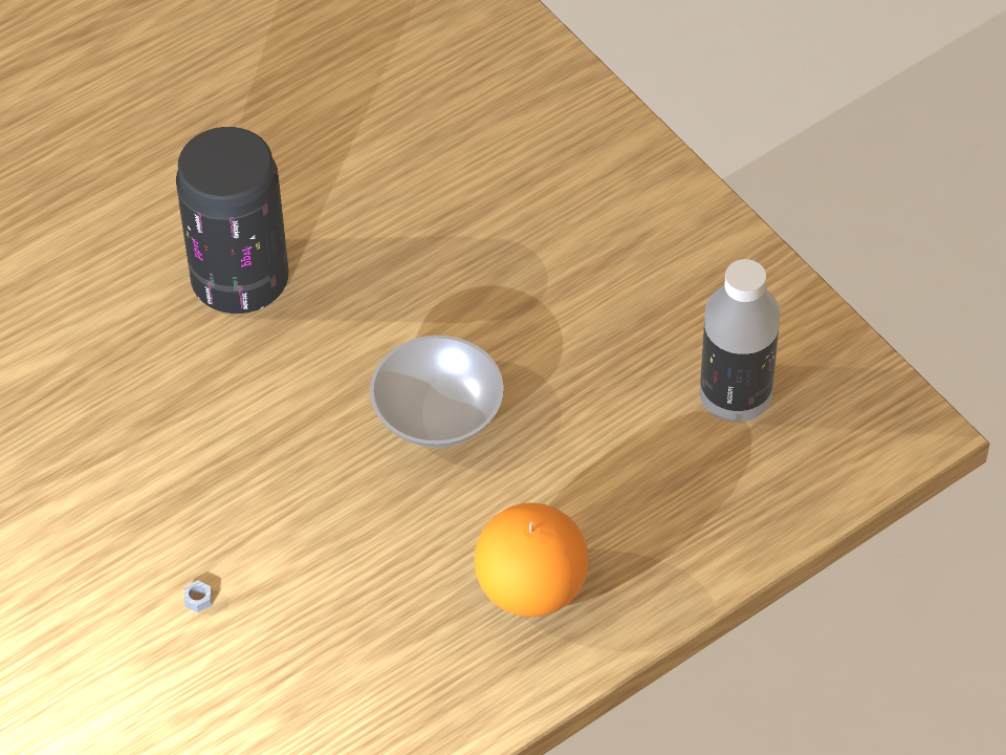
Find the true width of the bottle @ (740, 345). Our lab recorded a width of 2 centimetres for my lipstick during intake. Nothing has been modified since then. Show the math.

Distance from the camera: about 236.1 cm
Edge pixels: (704, 337), (777, 343)
Apparent size = sqrt((777 - 704)^2 + (343 - 337)^2) = 73 px
Focal length: about 3150 px
True size = distance from the camera * apparent size / focal length = 236.1 * 73 / 3150 = 5.5 cm
